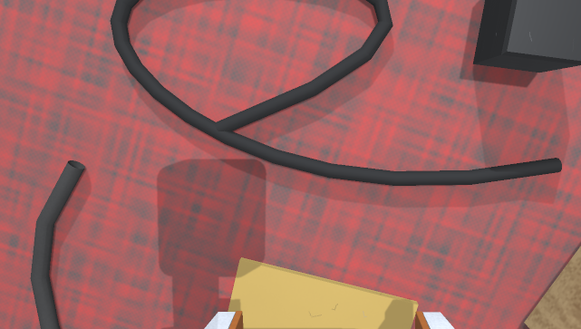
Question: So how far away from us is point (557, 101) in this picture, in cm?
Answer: 12.6

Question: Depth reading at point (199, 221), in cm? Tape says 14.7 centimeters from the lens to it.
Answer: 14.7

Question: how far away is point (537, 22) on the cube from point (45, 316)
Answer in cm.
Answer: 20.3

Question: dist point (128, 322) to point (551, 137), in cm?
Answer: 18.1

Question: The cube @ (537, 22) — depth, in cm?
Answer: 10.2

